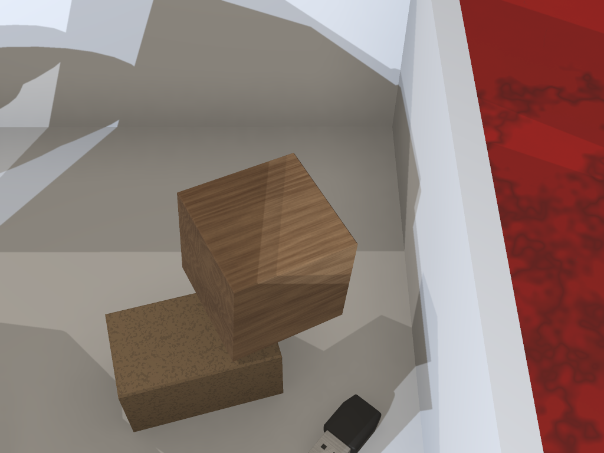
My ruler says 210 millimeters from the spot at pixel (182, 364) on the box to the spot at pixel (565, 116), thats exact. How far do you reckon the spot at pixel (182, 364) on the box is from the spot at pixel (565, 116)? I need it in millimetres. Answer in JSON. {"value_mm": 210}
